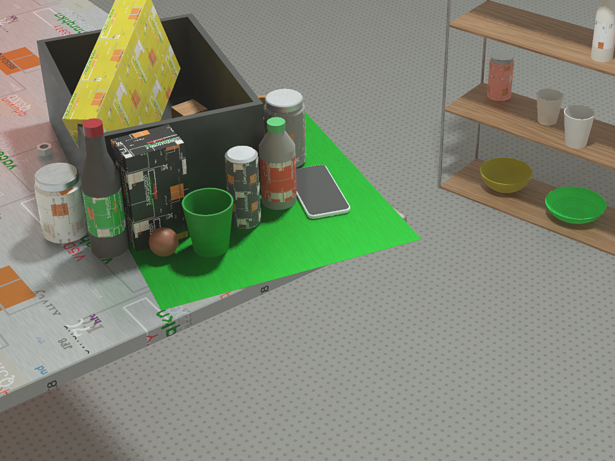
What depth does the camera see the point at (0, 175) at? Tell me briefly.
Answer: It's about 2.1 metres away.
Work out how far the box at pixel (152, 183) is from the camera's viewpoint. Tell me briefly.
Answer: That's 1.84 metres.
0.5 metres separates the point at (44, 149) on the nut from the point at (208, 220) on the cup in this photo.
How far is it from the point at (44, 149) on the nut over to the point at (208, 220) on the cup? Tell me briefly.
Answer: It's 0.5 metres, as stated.
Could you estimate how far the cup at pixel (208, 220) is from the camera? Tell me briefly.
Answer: 1.91 metres.
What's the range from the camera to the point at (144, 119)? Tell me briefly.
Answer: Depth: 2.15 metres.
